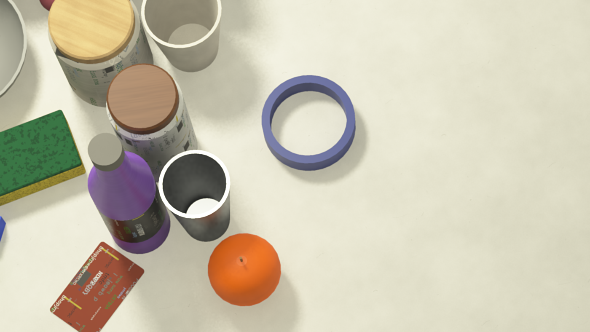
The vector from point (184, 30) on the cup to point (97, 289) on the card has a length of 0.28 m.
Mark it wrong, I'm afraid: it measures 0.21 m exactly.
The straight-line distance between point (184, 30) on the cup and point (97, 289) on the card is 0.21 m.
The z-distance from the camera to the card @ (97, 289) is 1.38 m.
